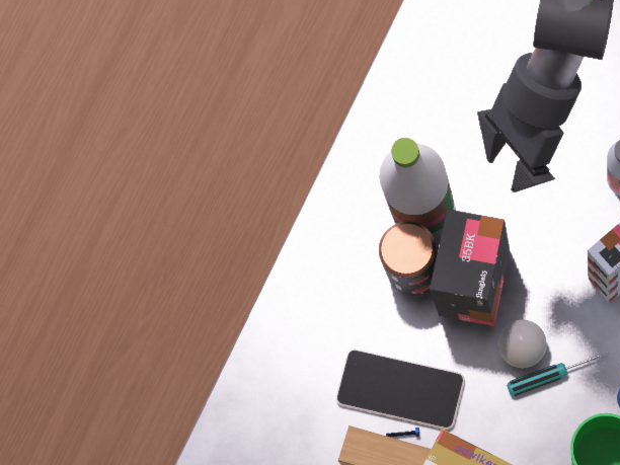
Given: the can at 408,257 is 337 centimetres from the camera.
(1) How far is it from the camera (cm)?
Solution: 337 centimetres
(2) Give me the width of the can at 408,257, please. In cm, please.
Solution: around 7 centimetres
